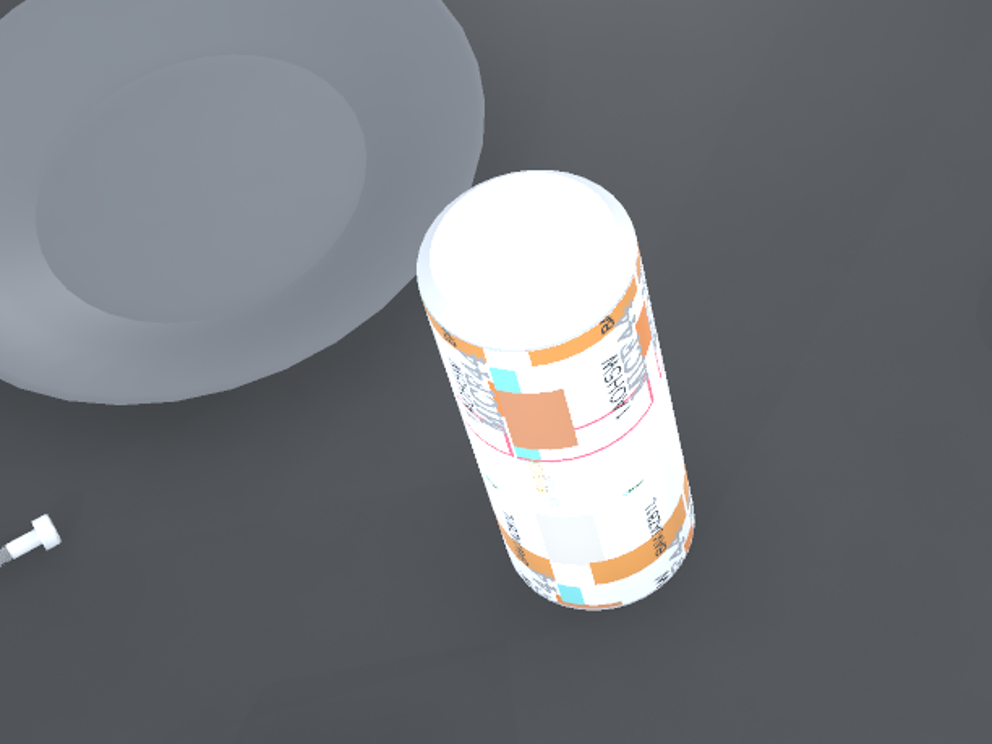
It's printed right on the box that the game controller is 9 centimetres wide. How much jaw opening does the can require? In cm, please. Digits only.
5.1

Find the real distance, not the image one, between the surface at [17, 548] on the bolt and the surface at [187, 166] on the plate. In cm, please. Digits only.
14.5

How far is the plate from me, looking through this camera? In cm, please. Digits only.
77.4

